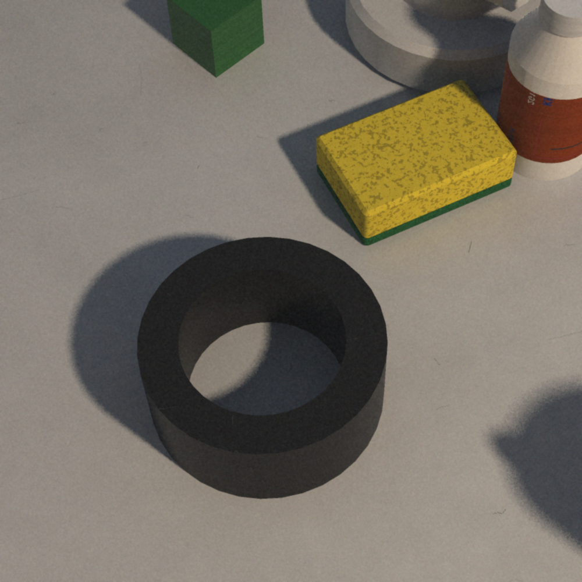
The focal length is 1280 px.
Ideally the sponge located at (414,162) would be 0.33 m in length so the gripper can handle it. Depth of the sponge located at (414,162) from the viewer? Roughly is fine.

0.65 m

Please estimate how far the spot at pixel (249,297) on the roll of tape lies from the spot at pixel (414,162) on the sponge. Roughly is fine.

0.11 m

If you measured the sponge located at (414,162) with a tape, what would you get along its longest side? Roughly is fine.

0.09 m

